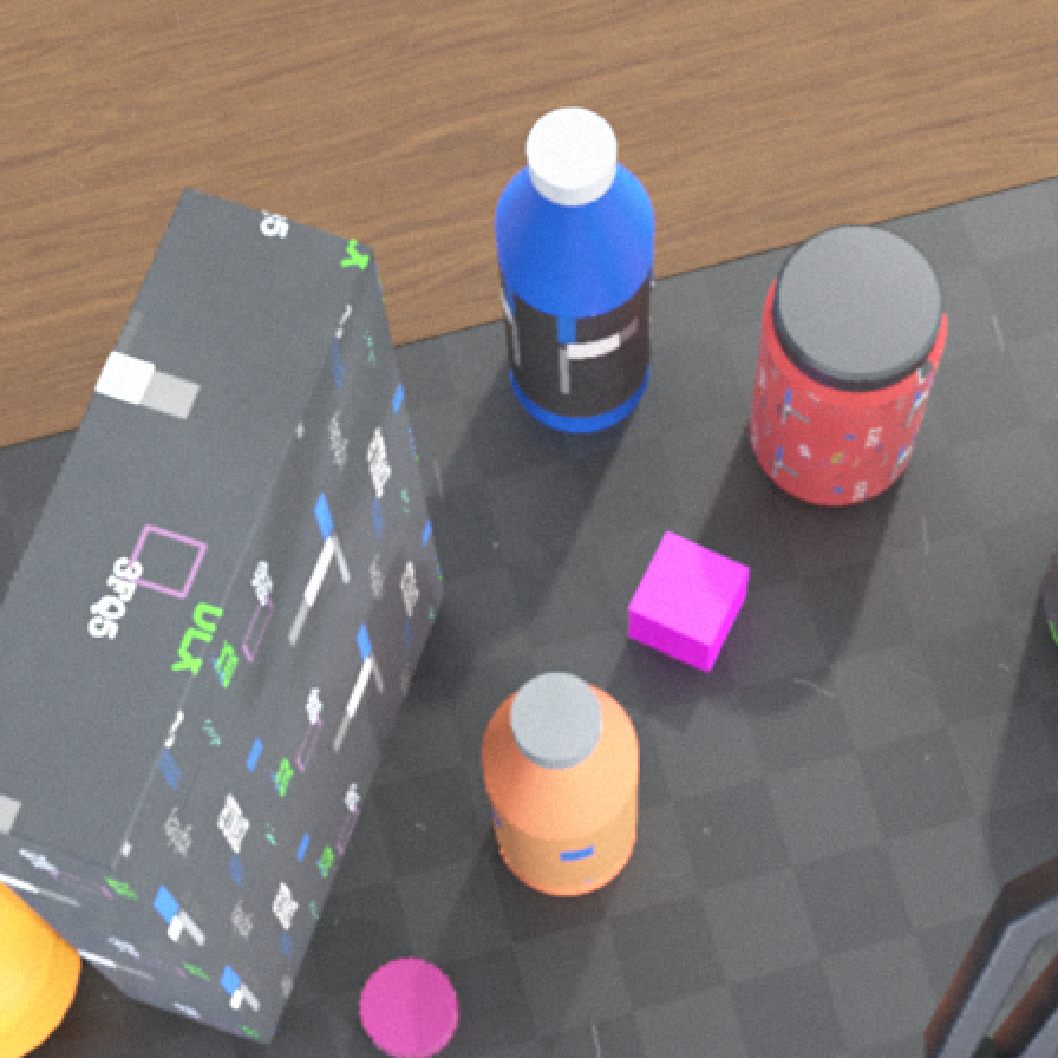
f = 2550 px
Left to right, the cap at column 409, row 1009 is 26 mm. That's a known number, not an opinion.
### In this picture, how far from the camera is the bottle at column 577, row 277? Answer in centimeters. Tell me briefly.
It's 69 cm away.

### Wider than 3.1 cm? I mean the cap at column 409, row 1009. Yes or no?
no

